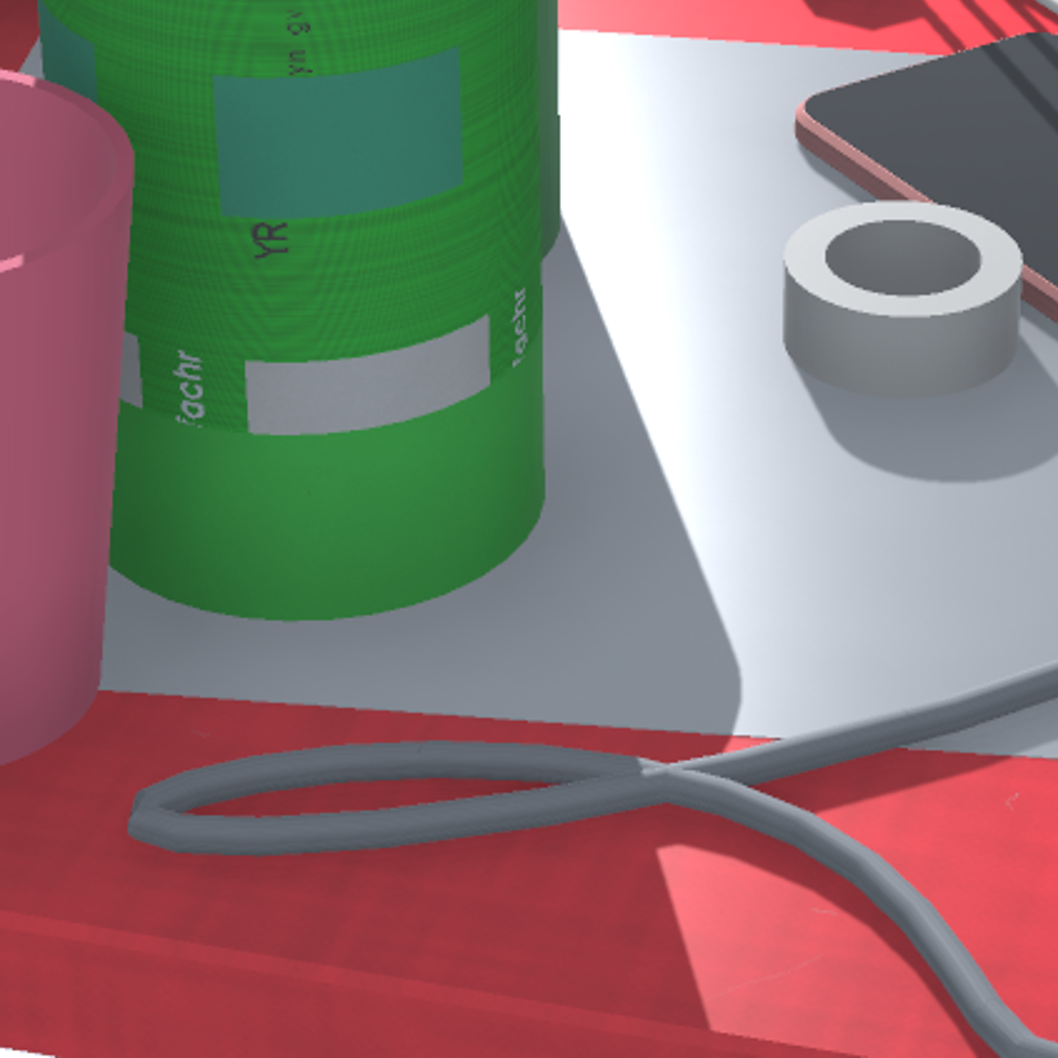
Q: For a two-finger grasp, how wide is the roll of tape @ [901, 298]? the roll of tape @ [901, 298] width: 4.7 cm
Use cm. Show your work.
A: Actual size: about 4.7 cm (as stated)
There's nothing to calculate: the width is 4.7 cm.
